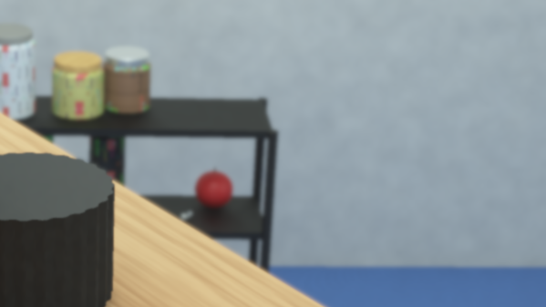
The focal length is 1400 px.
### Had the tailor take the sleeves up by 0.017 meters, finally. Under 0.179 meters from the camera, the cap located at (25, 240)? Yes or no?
No

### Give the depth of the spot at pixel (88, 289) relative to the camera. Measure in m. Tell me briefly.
In camera coordinates, the spot at pixel (88, 289) has a depth of 0.292 meters.

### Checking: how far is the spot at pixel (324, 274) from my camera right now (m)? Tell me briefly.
The z-distance from the camera to the spot at pixel (324, 274) is 3.495 meters.

